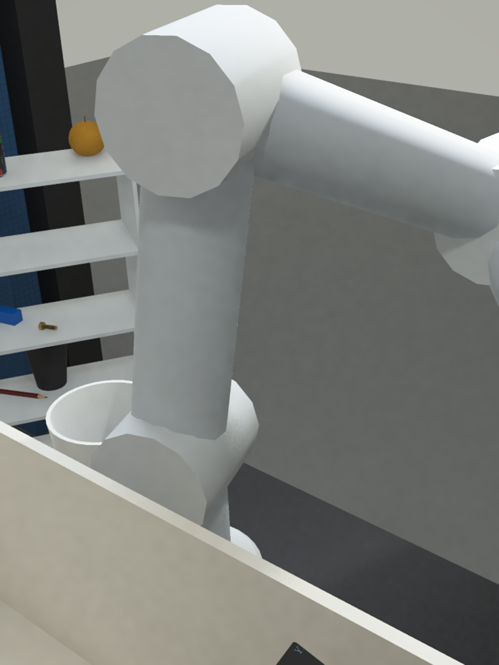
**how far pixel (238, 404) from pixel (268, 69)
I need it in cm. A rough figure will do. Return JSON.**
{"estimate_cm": 23}

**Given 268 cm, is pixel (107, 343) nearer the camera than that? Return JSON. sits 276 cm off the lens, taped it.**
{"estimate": false}

